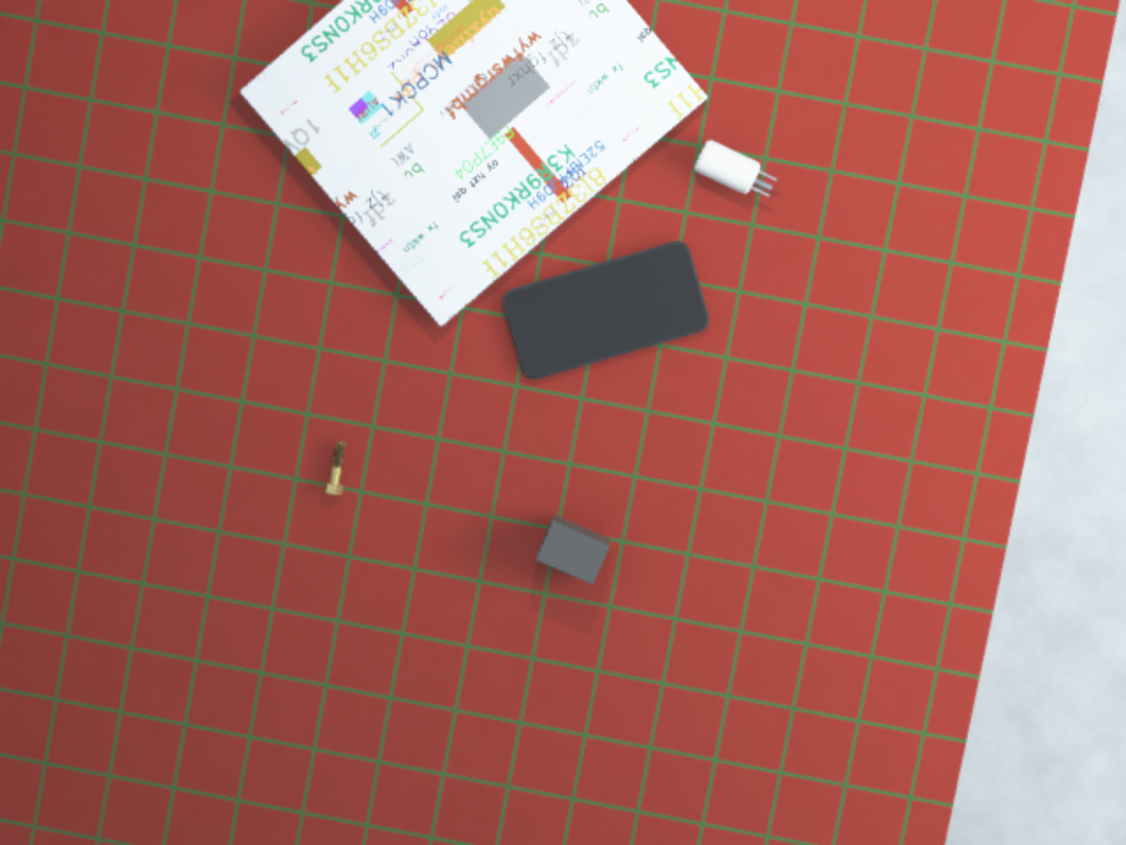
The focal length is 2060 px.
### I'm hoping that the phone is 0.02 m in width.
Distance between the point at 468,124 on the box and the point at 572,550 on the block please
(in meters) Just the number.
0.32

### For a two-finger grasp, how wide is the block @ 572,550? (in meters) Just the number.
0.05

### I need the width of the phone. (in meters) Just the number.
0.07

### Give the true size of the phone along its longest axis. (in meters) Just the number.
0.15

